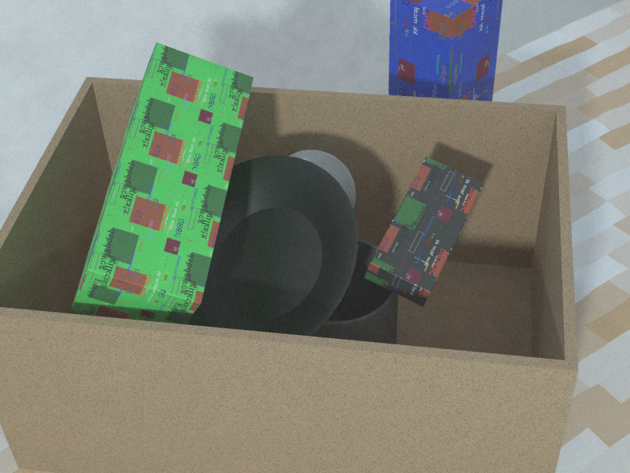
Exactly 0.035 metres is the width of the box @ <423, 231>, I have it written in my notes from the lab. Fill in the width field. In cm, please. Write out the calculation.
Actual size = 3.5 cm, as given
No estimate is needed, so the answer is 3.5 cm.
